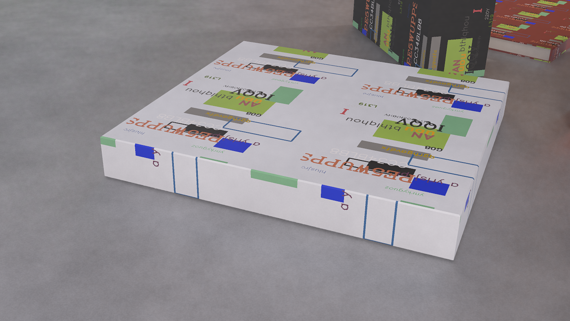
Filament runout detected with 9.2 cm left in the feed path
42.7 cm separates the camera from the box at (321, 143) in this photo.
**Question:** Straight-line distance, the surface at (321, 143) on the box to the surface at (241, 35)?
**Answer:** 30.2 cm

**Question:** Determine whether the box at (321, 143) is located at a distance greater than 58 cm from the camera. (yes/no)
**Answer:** no

